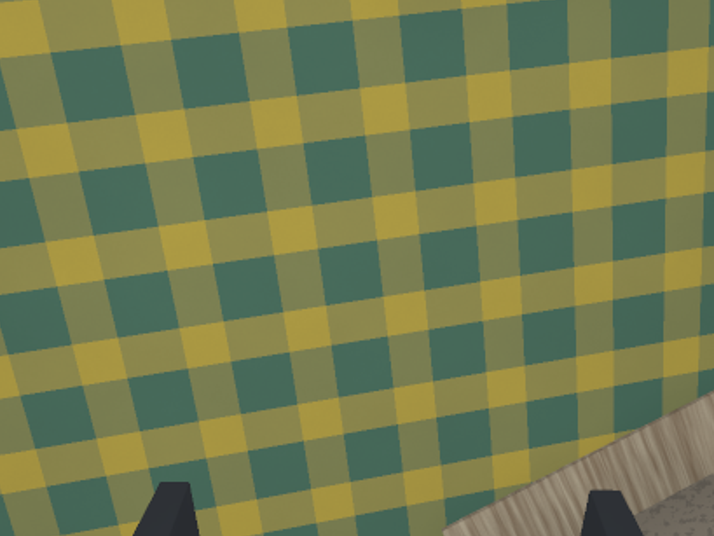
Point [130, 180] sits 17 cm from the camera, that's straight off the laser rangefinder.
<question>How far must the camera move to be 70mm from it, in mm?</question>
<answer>100mm</answer>
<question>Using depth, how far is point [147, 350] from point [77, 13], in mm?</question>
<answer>91mm</answer>
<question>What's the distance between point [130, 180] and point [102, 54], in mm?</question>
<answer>32mm</answer>
